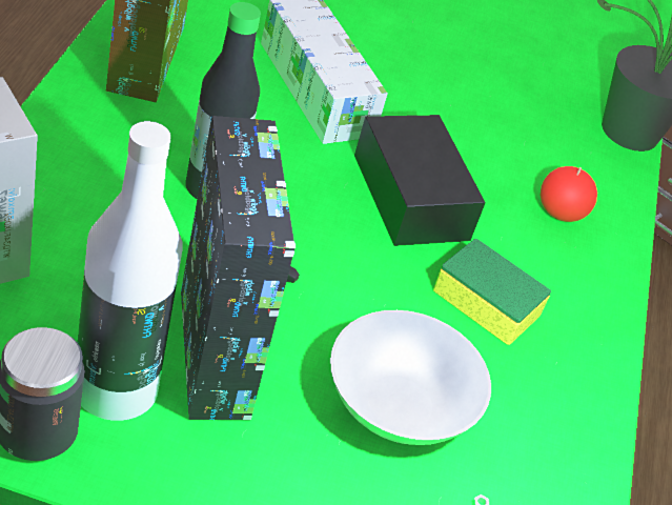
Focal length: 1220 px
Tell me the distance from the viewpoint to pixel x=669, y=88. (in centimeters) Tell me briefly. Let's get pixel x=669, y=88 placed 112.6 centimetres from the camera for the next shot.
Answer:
Close to 148.8 centimetres.
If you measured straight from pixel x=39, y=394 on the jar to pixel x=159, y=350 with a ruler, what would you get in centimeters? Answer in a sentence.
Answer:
It's about 11.5 centimetres.
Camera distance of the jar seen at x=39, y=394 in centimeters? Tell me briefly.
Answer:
Somewhere near 98.7 centimetres.
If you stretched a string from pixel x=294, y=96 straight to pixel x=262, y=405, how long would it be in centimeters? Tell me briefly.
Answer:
About 47.3 centimetres.
